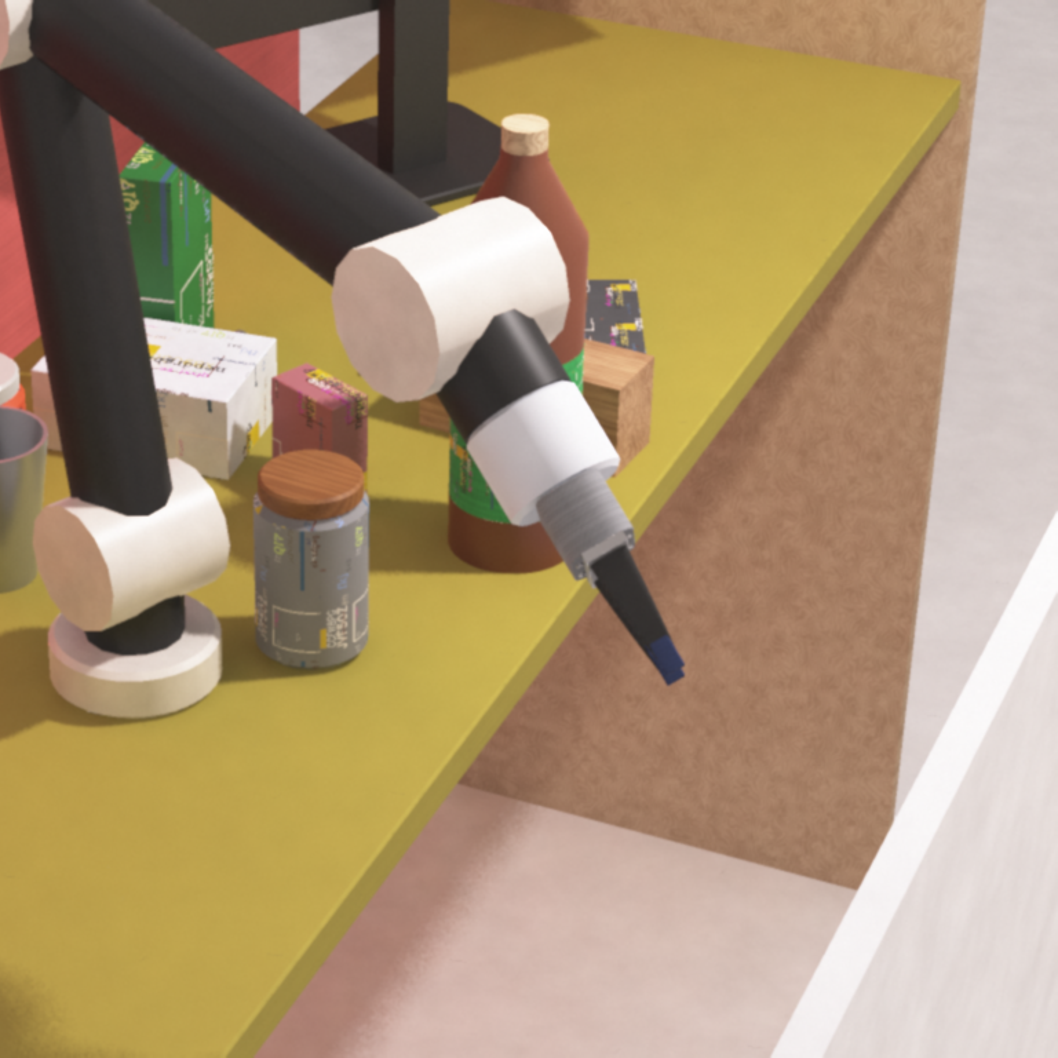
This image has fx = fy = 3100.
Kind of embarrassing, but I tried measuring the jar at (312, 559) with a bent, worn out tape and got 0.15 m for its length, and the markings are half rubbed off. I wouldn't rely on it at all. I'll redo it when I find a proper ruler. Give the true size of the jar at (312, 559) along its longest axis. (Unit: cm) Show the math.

Distance ≈ 198.5 cm
Edge pixels: (311, 451), (311, 668)
Size in pixels = 668 - 451 = 217 px
Physical size = distance × size in pixels / focal length = 198.5 × 217 / 3100 = 13.9 cm
